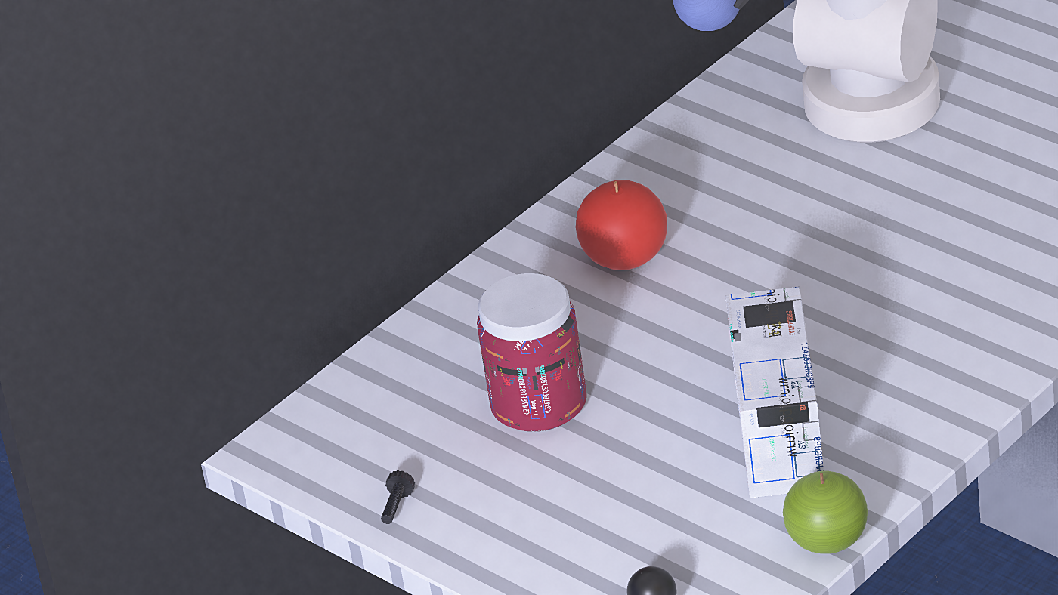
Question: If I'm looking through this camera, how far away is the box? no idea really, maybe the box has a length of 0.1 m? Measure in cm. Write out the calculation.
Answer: Actual size ≈ 17.7 cm
Opposite edges: (763, 291), (788, 491)
Apparent size = √((788 − 763)² + (491 − 291)²) = 202 px
Focal length ≈ 3890 px
Distance from the camera = focal length × actual size / apparent size = 3890 × 17.7 / 202 = 340.9 cm
